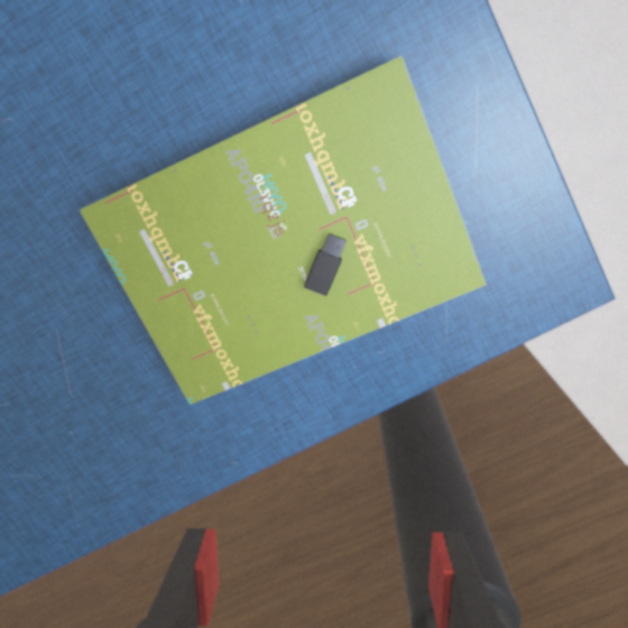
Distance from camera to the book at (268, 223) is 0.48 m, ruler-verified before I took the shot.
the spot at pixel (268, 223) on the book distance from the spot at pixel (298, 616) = 0.88 m
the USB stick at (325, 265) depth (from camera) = 0.48 m
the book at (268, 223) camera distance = 0.48 m
